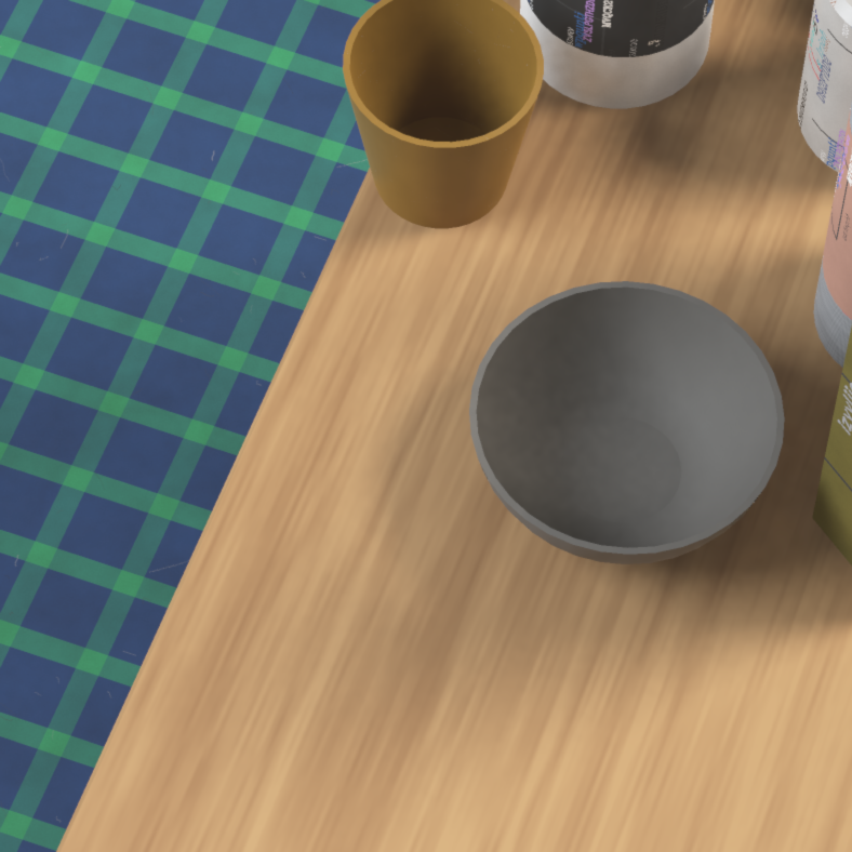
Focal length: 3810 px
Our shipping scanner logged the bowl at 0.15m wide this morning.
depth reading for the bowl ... 1.94m
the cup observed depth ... 2.02m
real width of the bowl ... 0.15m
